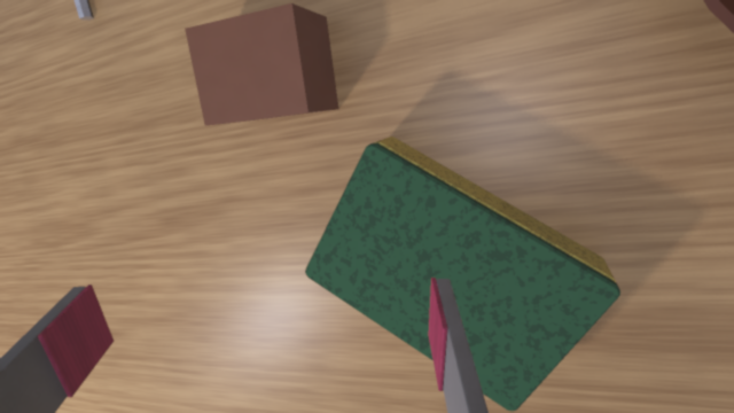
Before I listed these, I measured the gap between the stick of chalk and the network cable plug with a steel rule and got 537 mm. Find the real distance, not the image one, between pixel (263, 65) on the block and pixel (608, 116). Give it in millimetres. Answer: 142 mm
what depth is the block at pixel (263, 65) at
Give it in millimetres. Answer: 173 mm
